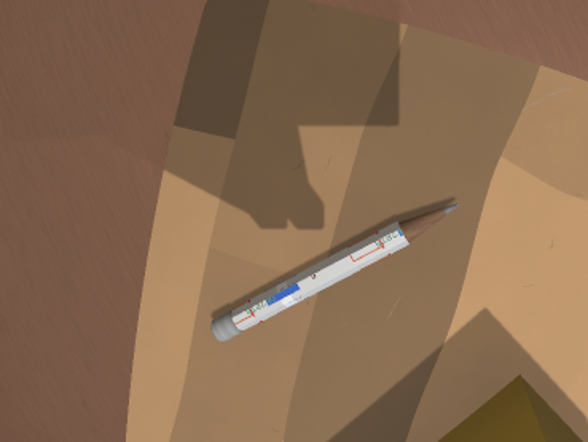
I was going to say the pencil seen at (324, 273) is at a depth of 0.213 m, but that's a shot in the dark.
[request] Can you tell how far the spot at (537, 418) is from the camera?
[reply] 0.181 m.
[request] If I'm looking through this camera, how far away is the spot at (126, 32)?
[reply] 0.232 m.
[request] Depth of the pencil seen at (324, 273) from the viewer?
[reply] 0.219 m.
